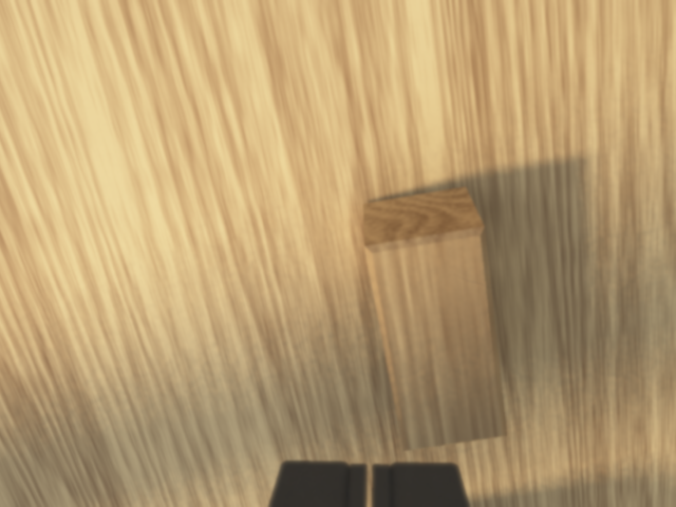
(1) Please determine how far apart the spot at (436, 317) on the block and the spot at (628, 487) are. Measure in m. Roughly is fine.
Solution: approximately 0.1 metres
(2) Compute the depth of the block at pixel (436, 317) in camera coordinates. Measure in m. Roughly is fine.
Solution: approximately 0.15 metres
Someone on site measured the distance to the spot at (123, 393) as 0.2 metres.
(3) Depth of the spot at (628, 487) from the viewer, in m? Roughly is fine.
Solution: approximately 0.21 metres
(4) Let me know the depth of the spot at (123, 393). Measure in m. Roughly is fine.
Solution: 0.2 metres
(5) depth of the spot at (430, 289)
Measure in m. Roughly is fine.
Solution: approximately 0.15 metres
